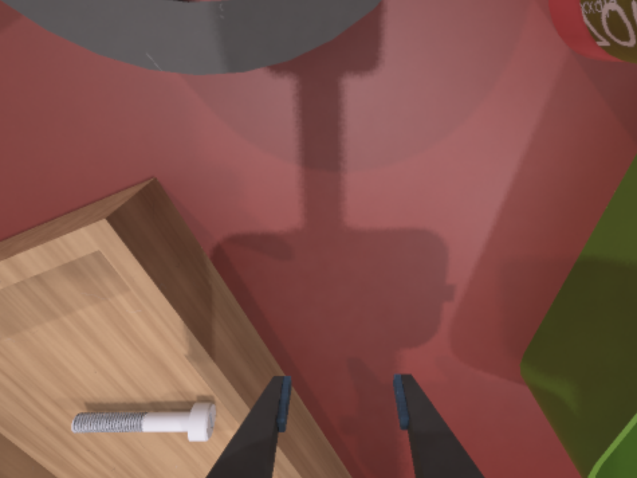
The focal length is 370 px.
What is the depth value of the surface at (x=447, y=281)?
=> ~14.9 centimeters
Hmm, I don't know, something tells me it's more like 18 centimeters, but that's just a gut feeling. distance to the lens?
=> ~14.9 centimeters
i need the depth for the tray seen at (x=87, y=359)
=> ~16.5 centimeters
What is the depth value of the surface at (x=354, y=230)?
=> ~13.8 centimeters
